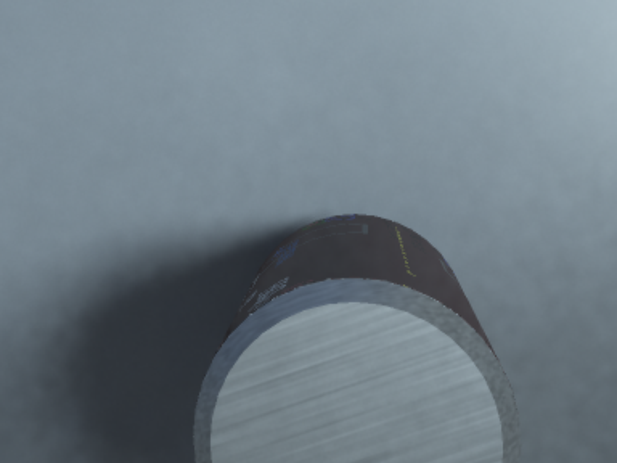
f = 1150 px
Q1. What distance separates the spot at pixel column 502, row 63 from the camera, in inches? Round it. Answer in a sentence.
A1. Along the camera's viewing axis, the spot at pixel column 502, row 63 is 14 inches out.

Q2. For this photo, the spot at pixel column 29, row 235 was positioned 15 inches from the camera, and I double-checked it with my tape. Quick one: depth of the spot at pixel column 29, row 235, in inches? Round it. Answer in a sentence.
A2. The depth of the spot at pixel column 29, row 235 is 15 inches.

